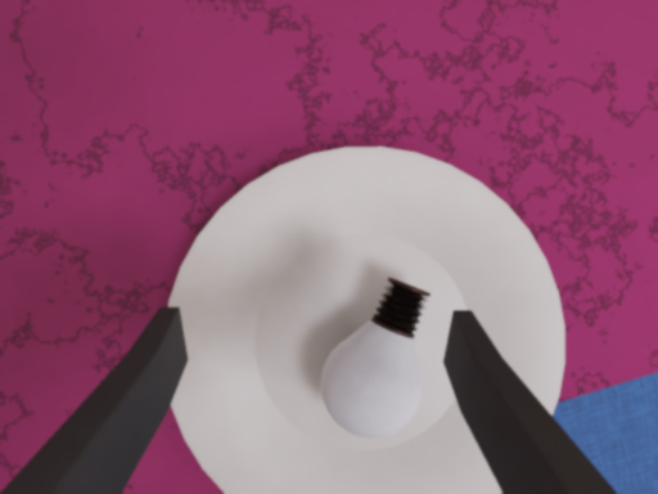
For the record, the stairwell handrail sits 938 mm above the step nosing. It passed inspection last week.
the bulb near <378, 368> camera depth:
215 mm
